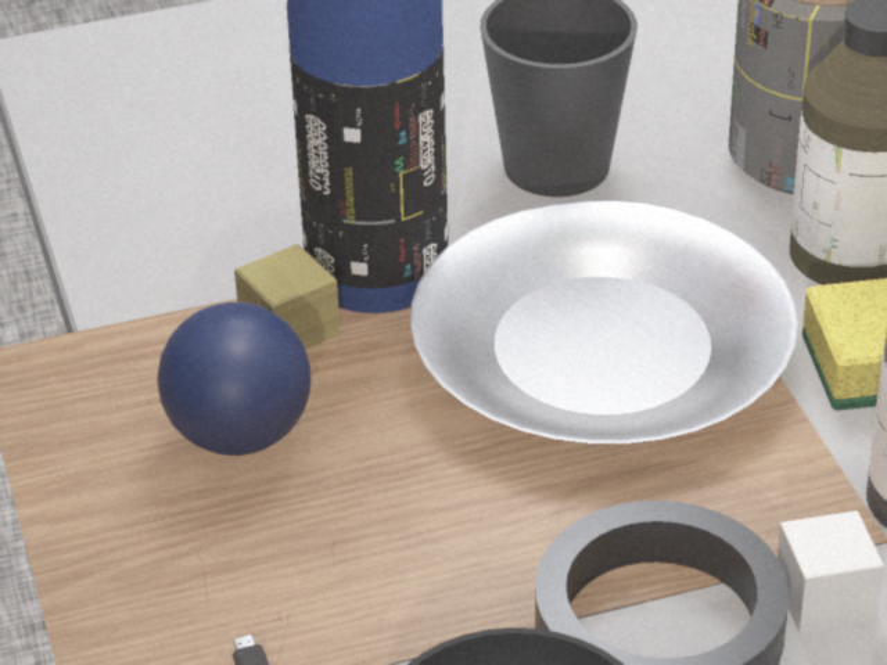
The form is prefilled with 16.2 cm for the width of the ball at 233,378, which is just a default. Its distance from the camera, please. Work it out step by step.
Real size ≈ 6.5 cm
Opposite edges: (167, 345), (302, 412)
Size in pixels = √((302 - 167)² + (412 - 345)²) = 151 px
Focal length ≈ 2390 px
Depth = focal length × real size / size in pixels = 2390 × 6.5 / 151 = 102.9 cm
